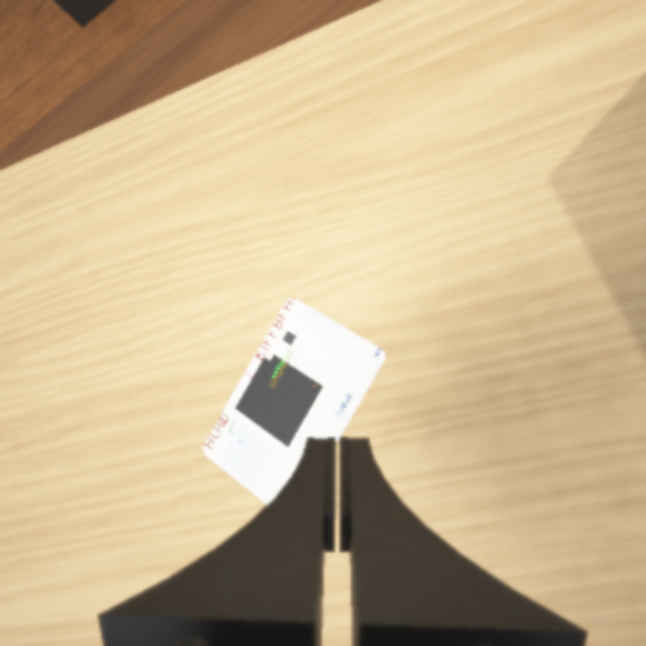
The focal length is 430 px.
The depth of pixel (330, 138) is 211 mm.
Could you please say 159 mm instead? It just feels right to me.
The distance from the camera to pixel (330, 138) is 211 mm.
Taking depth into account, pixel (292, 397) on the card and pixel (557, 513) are 114 mm apart.
